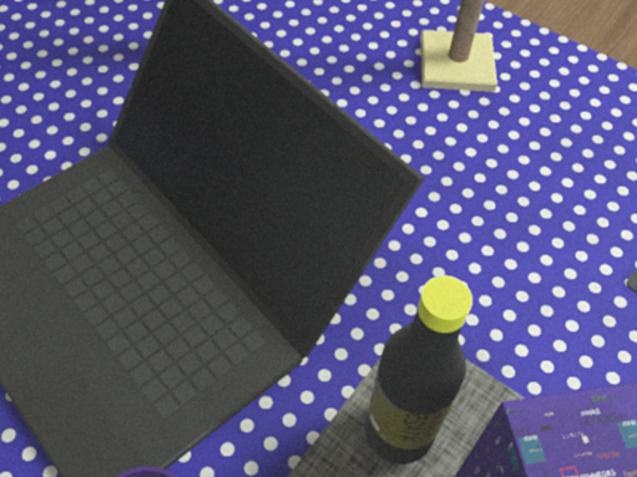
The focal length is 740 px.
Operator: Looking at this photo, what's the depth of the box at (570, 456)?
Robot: Approximately 46.3 cm
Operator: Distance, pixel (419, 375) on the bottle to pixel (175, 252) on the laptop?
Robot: Approximately 31.5 cm
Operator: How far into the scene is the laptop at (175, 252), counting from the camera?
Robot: Approximately 71.8 cm
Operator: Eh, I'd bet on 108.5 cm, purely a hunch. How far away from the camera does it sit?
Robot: Approximately 71.8 cm
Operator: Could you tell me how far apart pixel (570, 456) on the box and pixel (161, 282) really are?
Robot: Approximately 39.7 cm
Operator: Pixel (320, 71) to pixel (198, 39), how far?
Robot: Approximately 22.4 cm
